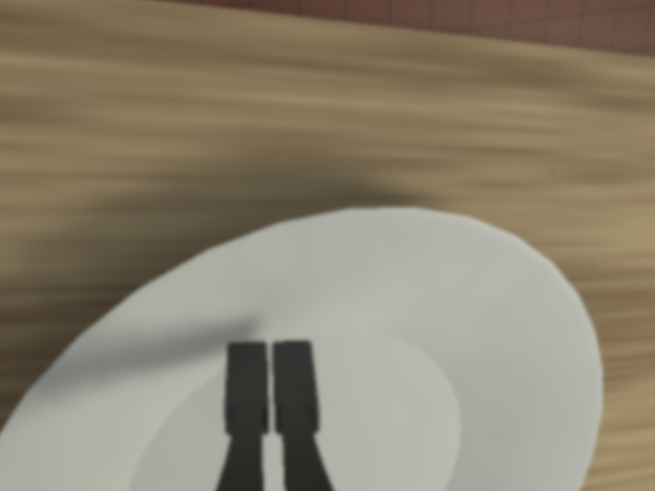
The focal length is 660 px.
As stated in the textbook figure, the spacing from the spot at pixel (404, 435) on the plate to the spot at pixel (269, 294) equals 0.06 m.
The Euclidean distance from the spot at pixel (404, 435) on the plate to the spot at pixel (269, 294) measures 0.06 m.
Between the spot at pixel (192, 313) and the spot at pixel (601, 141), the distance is 0.1 m.
